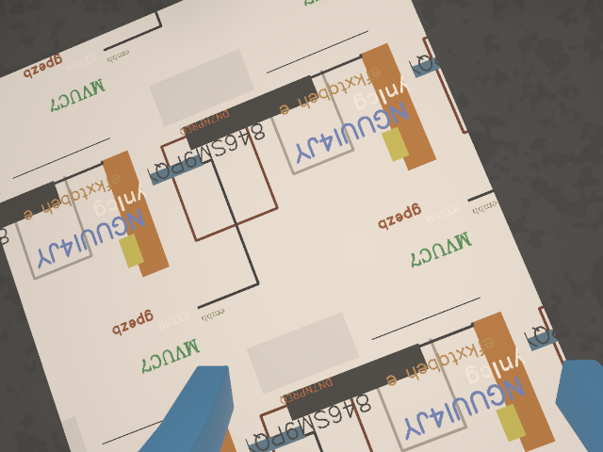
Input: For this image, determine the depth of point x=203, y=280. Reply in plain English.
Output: Roughly 183 millimetres from the viewpoint.
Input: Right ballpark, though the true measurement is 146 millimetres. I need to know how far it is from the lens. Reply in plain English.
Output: The stated value is 146 millimetres.
